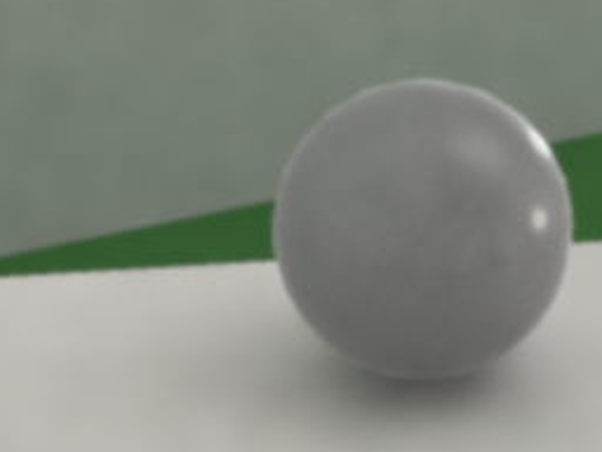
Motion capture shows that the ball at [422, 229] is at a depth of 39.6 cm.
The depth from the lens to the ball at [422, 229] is 39.6 cm.
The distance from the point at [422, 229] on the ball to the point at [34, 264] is 384.8 cm.
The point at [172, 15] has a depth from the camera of 426.5 cm.
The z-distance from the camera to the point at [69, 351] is 43 cm.
